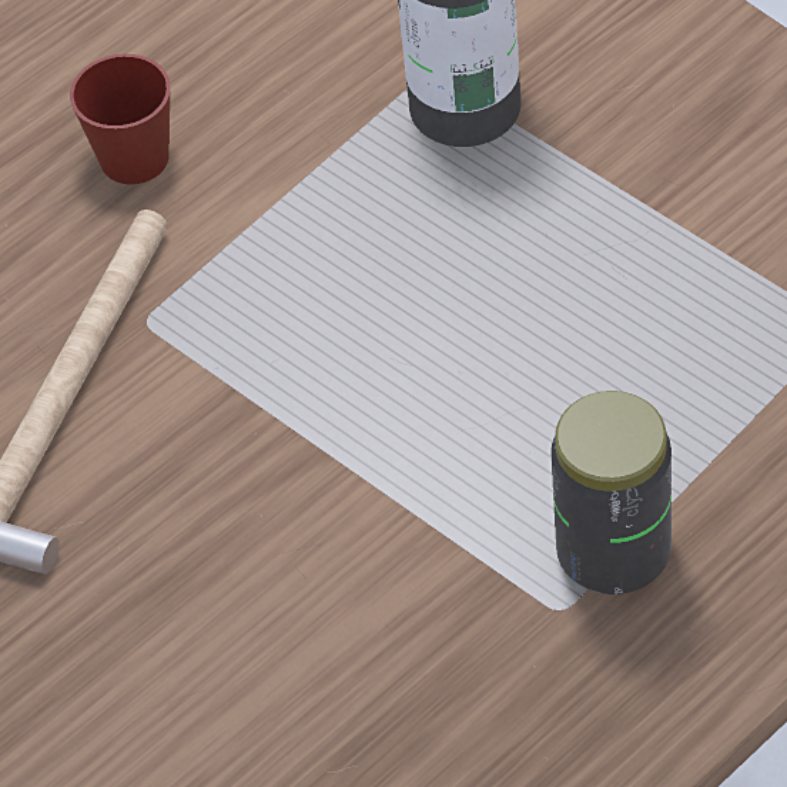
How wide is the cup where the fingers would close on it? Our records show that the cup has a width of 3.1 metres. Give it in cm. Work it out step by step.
3.1 metres can't be right, so I'll go by the picture.
Depth: about 226.2 cm
Edge pixels: (79, 119), (168, 119)
Size in pixels = 168 - 79 = 89 px
Focal length: about 3010 px
Physical size = depth * size in pixels / focal length = 226.2 * 89 / 3010 = 6.7 cm
